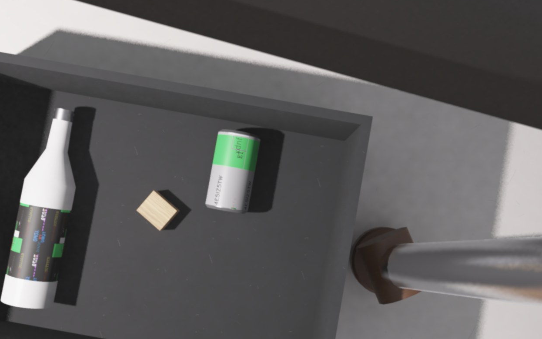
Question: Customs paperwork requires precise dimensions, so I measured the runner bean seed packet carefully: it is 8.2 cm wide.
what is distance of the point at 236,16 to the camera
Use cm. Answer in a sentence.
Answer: Along the camera's viewing axis, the point at 236,16 is 153.6 cm out.

